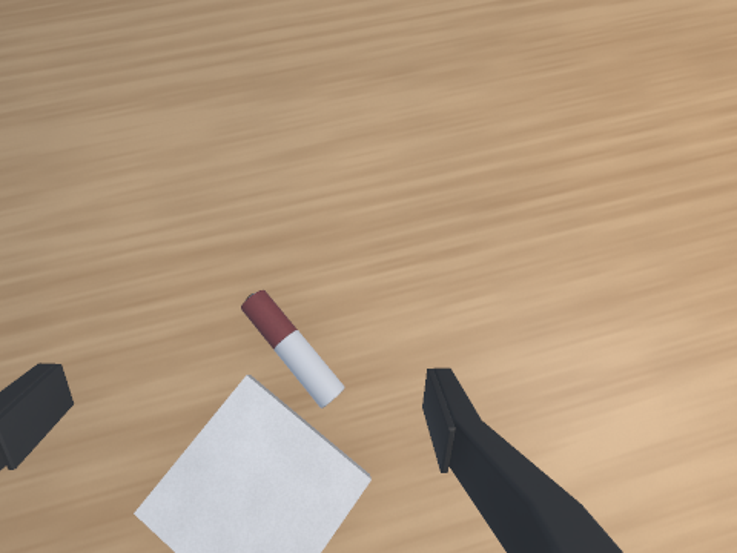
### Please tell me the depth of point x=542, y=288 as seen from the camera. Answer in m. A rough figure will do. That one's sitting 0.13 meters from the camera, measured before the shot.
0.13 meters

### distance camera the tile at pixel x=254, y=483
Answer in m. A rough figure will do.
0.1 meters

